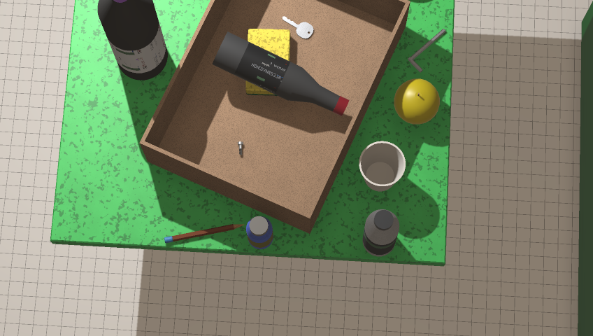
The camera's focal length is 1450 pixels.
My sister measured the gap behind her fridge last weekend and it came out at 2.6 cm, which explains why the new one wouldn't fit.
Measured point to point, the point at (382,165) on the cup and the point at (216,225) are 29 cm apart.
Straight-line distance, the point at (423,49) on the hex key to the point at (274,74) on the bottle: 28 cm.
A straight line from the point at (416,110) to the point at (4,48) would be 130 cm long.
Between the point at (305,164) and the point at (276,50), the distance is 20 cm.
